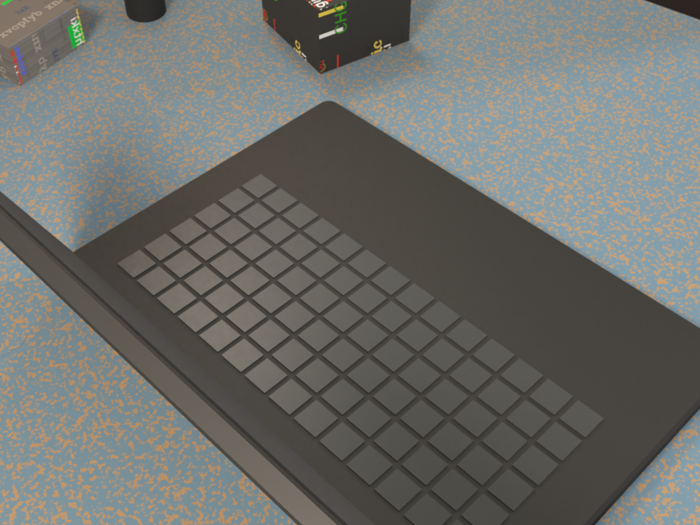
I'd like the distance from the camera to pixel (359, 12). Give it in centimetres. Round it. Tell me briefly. Depth: 69 centimeters.
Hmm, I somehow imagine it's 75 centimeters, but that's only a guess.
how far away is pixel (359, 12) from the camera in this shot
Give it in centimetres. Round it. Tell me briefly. About 69 centimeters.
